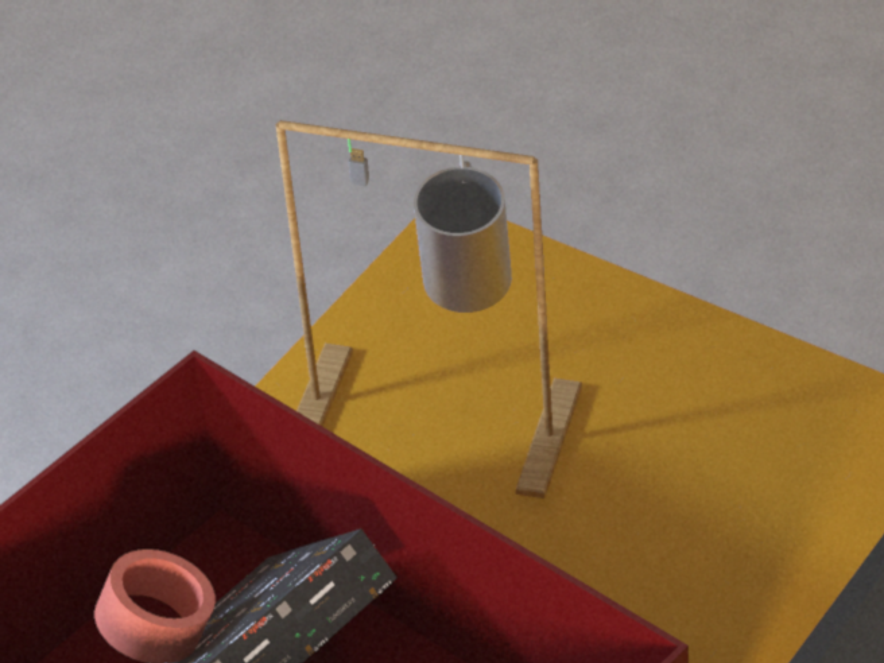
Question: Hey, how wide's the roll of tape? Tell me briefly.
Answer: I'd estimate 0.1 m.

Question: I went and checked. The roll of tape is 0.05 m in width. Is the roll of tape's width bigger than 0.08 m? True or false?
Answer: false

